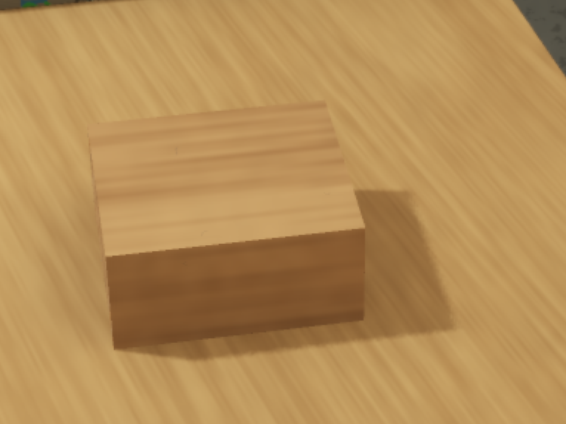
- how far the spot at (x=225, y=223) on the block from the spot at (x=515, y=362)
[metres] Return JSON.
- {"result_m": 0.058}
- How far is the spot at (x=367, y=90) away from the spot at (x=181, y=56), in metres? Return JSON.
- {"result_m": 0.043}
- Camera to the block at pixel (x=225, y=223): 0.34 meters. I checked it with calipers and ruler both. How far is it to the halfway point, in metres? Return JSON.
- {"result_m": 0.17}
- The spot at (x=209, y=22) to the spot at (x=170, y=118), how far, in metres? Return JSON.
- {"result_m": 0.072}
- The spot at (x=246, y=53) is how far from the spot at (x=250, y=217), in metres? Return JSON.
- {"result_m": 0.089}
